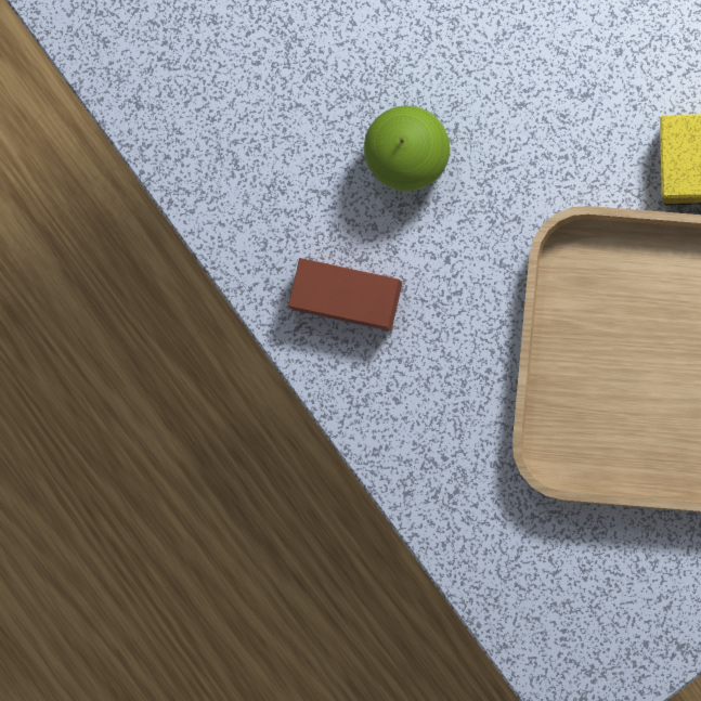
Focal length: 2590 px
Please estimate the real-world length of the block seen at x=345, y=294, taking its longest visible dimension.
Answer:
Approximately 0.08 meters
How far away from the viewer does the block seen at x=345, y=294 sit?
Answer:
Approximately 1.97 meters
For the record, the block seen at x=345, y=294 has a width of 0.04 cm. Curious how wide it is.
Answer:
Roughly 0.04 meters. The 0.04 cm figure must have the wrong number or unit.
